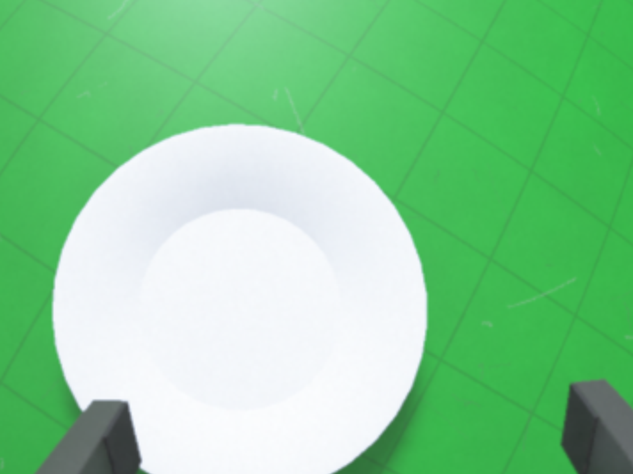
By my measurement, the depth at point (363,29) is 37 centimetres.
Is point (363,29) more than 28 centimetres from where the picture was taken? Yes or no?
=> Yes.
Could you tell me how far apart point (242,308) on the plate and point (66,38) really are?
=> 21 centimetres.
